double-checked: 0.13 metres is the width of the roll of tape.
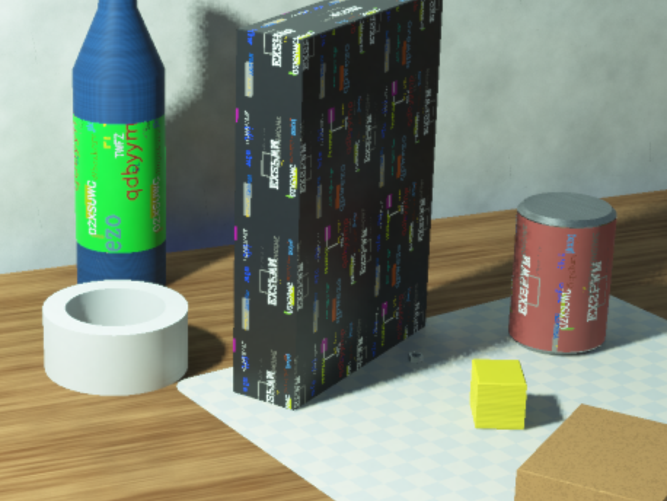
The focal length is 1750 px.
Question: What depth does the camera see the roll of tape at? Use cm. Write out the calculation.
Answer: True size ≈ 13.0 cm (from the question)
Edge pixels: (44, 337), (187, 337)
Size in the image = 187 - 44 = 143 px
Distance from the camera = focal length * true size / size in the image = 1750 * 13.0 / 143 = 159.1 cm
